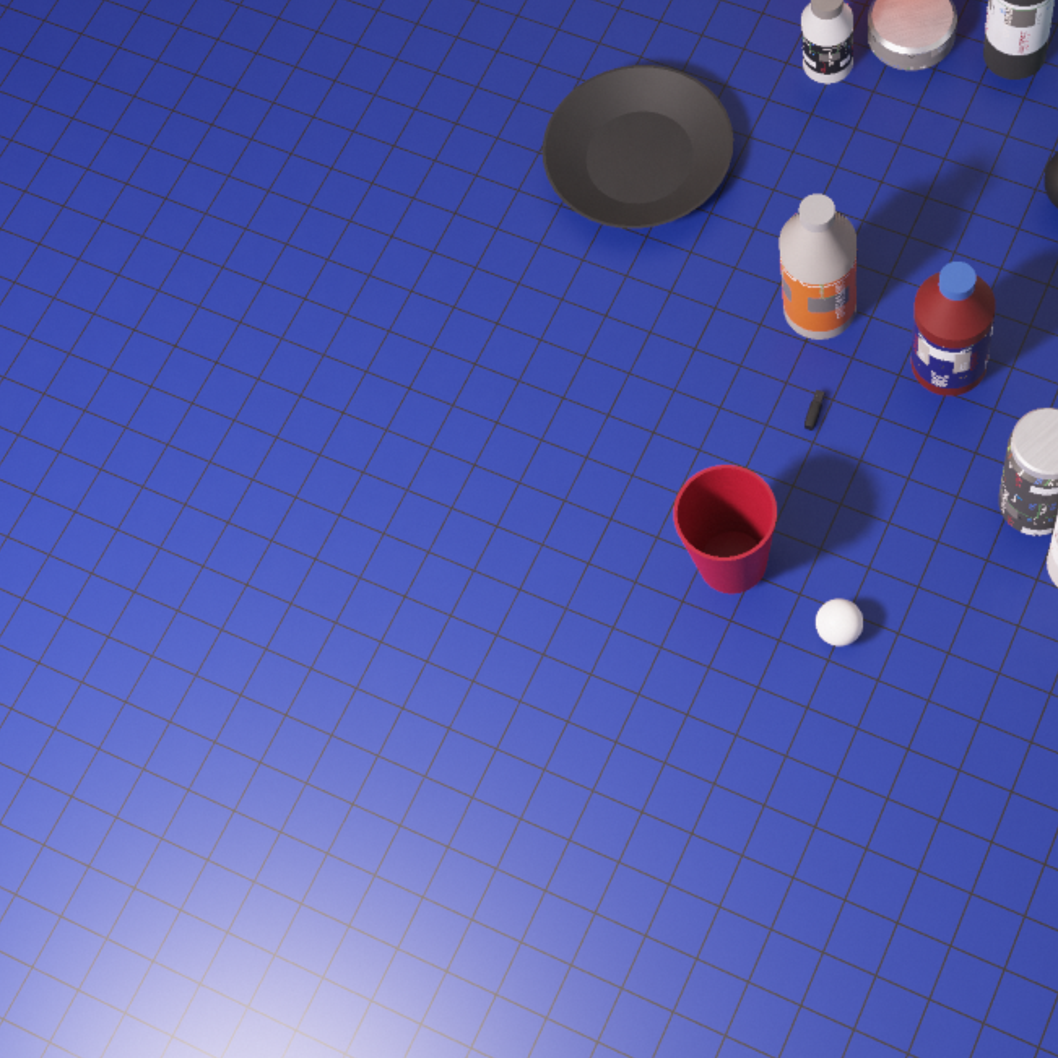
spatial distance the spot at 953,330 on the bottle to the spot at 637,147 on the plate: 40 cm.
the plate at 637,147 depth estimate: 190 cm.
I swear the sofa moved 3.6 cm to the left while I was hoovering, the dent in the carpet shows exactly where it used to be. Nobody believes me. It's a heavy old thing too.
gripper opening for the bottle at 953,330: 6 cm.
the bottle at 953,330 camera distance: 167 cm.
